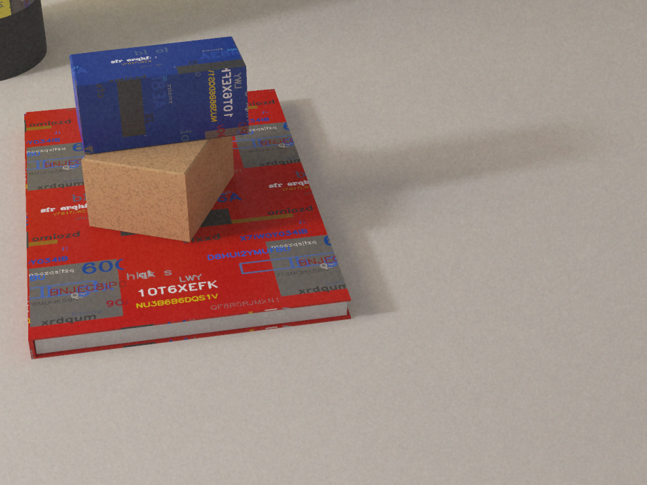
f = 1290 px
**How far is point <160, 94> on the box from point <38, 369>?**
About 14.1 cm

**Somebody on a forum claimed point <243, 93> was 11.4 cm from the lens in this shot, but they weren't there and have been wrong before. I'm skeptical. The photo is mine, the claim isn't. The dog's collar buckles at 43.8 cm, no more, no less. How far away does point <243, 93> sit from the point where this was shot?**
About 62 cm

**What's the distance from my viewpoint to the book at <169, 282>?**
About 59.8 cm

